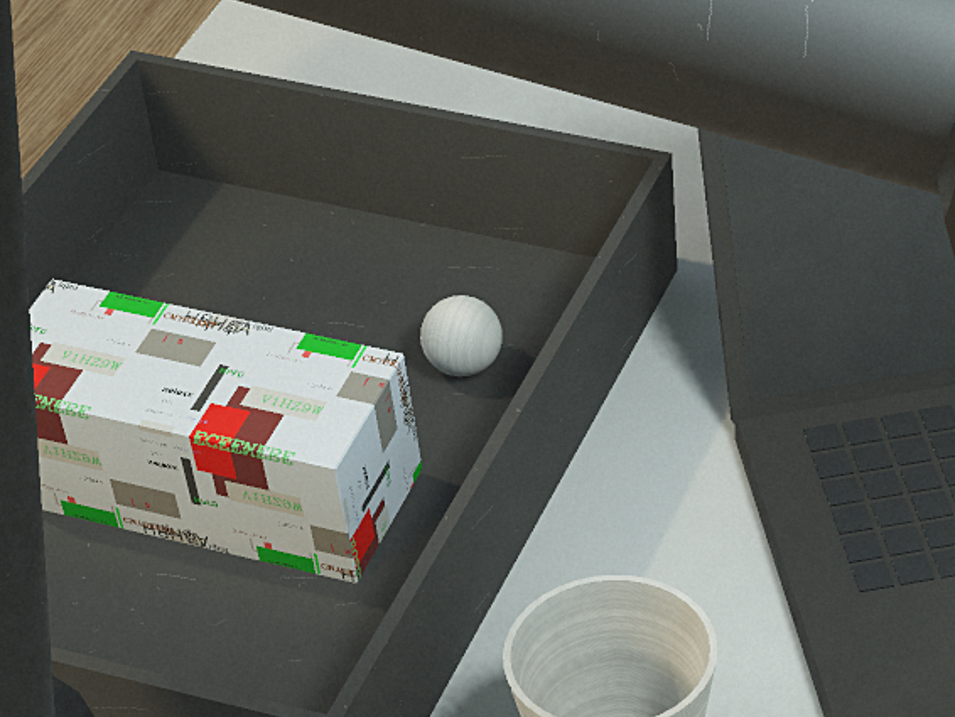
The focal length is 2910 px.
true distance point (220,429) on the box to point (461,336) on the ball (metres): 0.15
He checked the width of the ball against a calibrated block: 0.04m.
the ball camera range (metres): 1.47
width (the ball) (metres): 0.04
